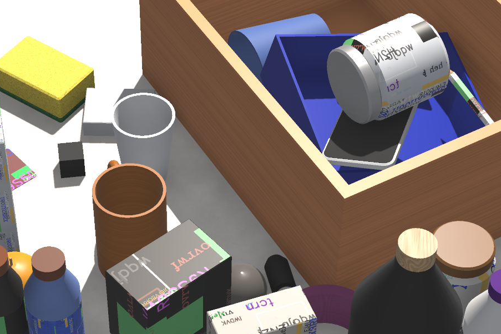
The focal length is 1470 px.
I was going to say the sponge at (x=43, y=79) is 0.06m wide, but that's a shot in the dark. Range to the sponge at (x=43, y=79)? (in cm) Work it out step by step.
Real span ≈ 7.0 cm
Edges: (28, 105), (57, 50)
Span in pixels = sqrt((57 - 28)^2 + (105 - 50)^2) = 62 px
Distance from the camera = focal length * real span / span in pixels = 1470 * 7.0 / 62 = 166.0 cm
